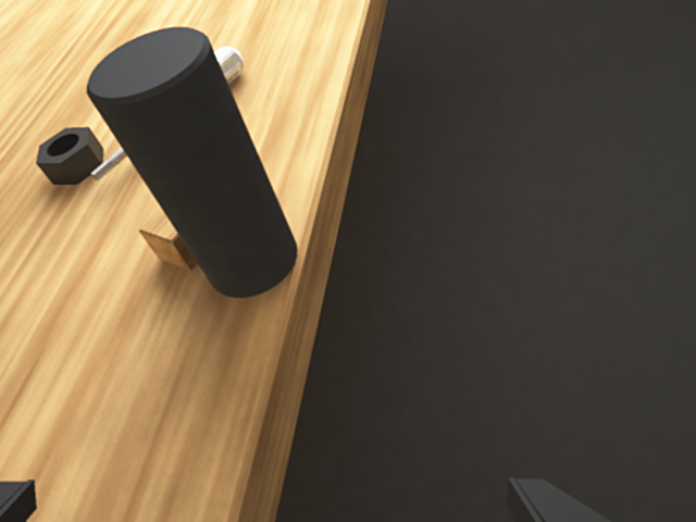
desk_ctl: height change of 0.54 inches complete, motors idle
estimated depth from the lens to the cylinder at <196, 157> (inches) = 5.6
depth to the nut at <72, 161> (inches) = 9.8
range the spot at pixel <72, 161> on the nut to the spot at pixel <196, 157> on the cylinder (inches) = 5.4
